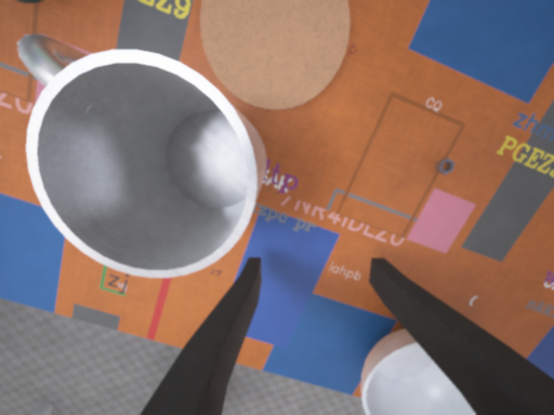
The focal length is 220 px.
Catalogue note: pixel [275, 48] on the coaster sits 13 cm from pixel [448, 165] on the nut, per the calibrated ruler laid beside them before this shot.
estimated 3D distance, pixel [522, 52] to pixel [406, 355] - 22 cm.
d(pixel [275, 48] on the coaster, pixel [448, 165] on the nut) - 13 cm.
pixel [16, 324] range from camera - 104 cm.
